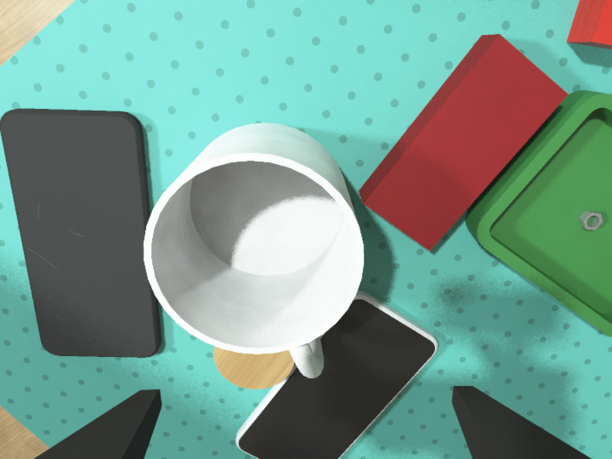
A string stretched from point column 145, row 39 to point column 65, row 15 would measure 3.9 centimeters.
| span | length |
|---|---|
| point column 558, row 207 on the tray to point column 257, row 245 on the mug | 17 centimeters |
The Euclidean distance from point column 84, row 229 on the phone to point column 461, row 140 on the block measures 20.6 centimeters.
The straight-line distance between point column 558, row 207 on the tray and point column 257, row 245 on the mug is 17 centimeters.
